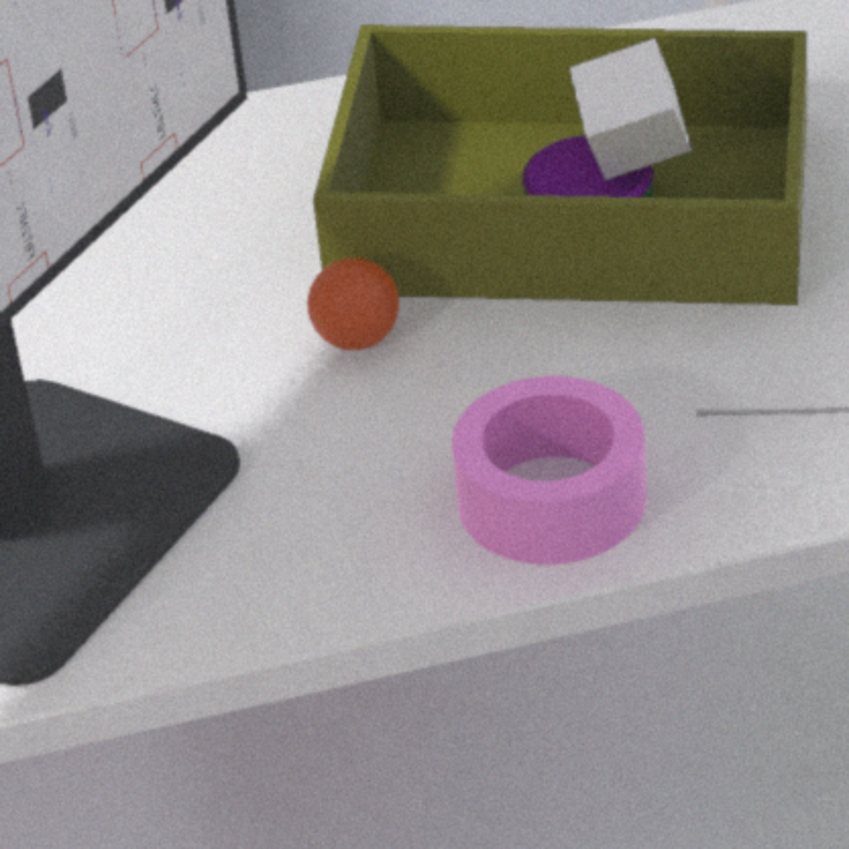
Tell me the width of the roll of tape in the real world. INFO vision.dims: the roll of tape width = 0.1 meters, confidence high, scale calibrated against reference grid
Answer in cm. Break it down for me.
True size ~ 10.0 cm (as stated)
Answer: 10.0 cm
